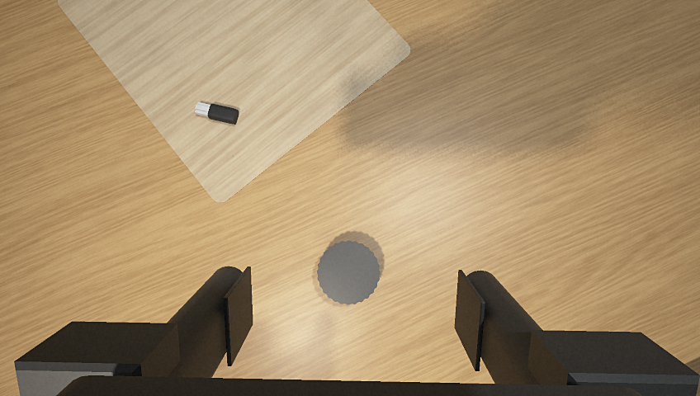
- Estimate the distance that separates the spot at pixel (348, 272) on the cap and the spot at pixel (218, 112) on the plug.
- Approximately 8.5 inches.
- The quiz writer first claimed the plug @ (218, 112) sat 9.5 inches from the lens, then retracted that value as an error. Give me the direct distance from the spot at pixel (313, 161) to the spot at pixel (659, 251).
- Approximately 14.7 inches.
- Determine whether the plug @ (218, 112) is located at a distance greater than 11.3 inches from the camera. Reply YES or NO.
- YES.
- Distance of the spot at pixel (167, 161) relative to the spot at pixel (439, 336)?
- Approximately 13.3 inches.
